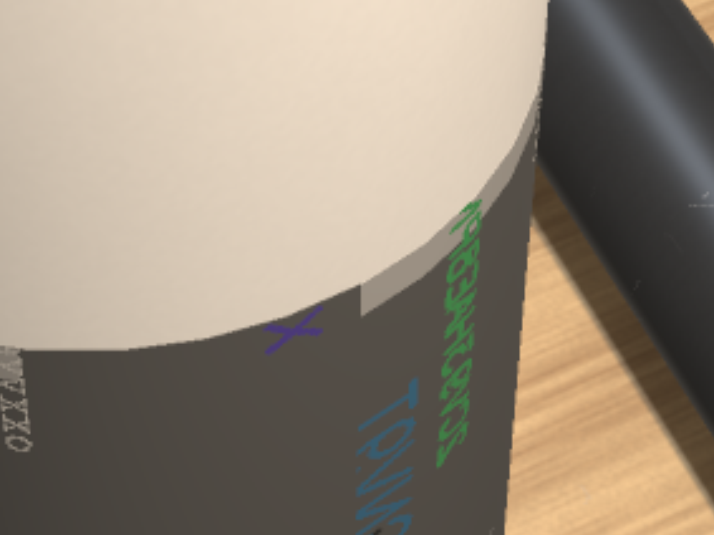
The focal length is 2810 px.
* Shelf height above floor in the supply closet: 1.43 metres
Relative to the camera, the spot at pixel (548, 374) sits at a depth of 0.32 metres.
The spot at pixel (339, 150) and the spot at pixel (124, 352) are 0.02 metres apart.
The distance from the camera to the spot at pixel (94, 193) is 0.16 metres.
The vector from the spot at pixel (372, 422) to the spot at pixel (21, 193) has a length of 0.04 metres.
